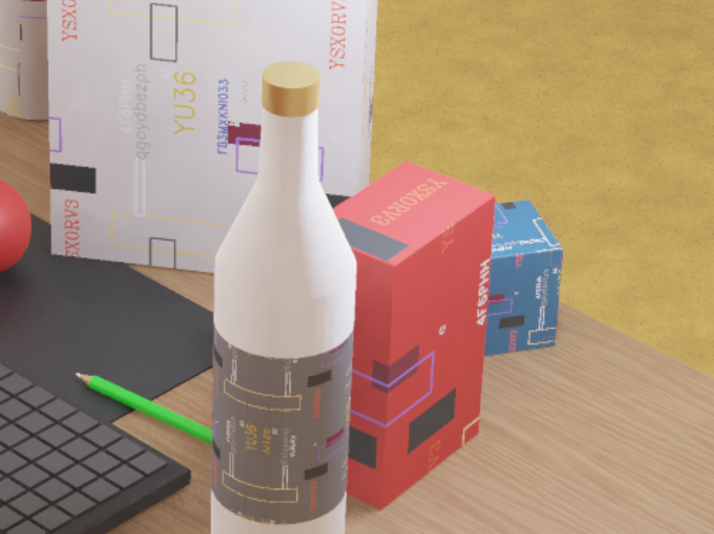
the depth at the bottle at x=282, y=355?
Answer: 1.6 m
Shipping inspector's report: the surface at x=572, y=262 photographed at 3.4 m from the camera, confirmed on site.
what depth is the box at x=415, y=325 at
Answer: 1.57 m
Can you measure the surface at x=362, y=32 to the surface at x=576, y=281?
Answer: 1.69 m
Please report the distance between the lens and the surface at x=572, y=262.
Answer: 3.4 m
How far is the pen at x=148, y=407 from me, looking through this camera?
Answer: 1.67 m
